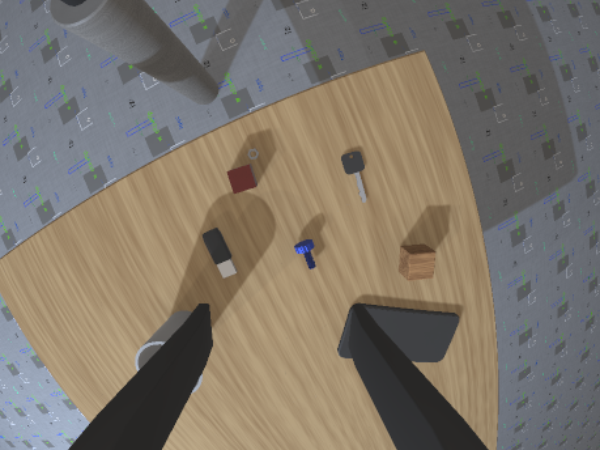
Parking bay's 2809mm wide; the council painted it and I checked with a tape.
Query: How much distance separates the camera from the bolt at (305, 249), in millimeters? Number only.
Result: 308
